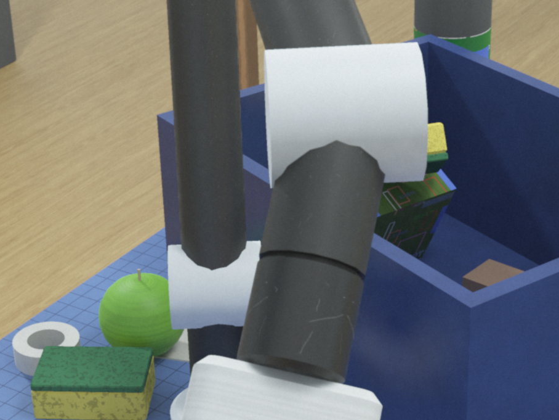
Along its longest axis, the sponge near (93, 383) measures 3.8 in.
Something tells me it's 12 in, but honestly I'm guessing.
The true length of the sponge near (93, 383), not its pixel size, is 3.8 in.
